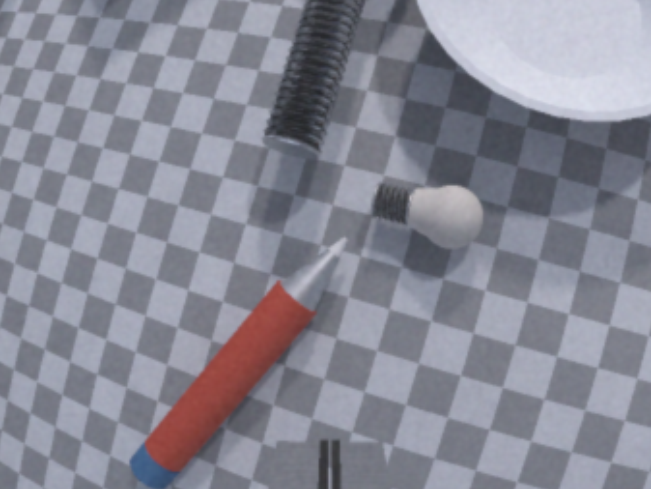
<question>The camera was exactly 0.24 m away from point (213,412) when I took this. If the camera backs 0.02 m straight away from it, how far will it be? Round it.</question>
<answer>0.26 m</answer>
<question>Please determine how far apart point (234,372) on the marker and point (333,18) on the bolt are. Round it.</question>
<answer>0.15 m</answer>
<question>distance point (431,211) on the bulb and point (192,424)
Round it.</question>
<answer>0.13 m</answer>
